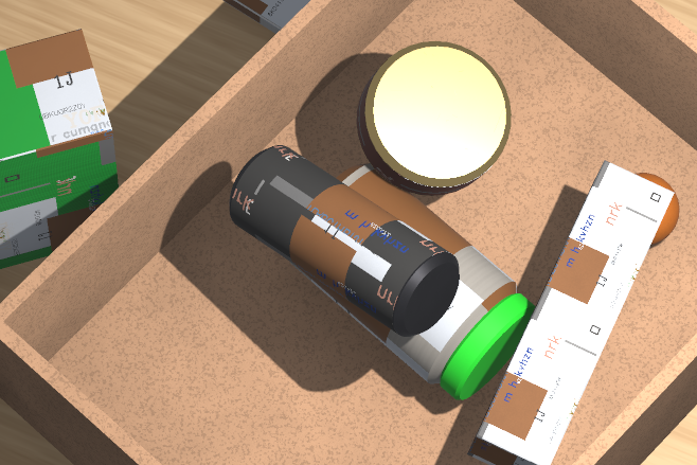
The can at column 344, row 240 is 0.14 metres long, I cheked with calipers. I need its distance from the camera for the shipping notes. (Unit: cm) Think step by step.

Real size ≈ 14.0 cm, as given
Endpoints: (240, 171), (447, 309)
Apparent size = sqrt((447 - 240)^2 + (309 - 171)^2) = 249 px
Focal length ≈ 3750 px
Depth = focal length * real size / apparent size = 3750 * 14.0 / 249 = 210.8 cm
